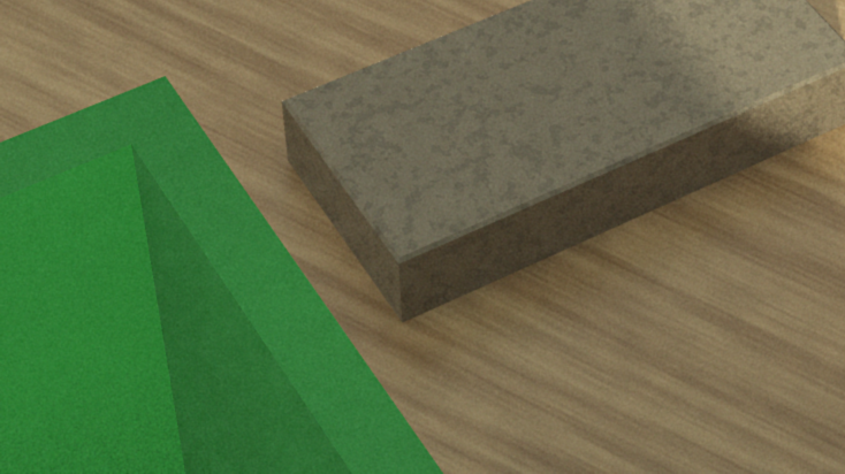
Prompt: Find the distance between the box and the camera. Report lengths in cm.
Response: 56.6 centimeters.

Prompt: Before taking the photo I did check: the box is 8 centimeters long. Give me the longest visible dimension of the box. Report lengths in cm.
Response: 8 centimeters.

